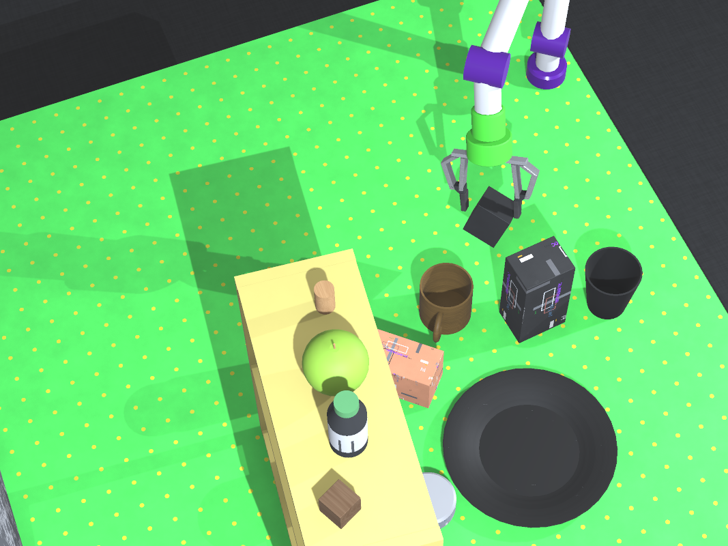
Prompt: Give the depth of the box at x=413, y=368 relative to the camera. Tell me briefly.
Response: 236 cm.

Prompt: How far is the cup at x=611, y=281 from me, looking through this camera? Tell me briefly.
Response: 251 cm or so.

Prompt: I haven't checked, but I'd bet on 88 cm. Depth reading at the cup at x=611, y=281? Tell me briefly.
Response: It's roughly 251 cm from the lens.

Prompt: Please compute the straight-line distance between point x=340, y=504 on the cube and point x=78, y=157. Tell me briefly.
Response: 110 cm or so.

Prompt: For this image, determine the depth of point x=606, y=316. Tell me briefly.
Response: It's about 248 cm away.

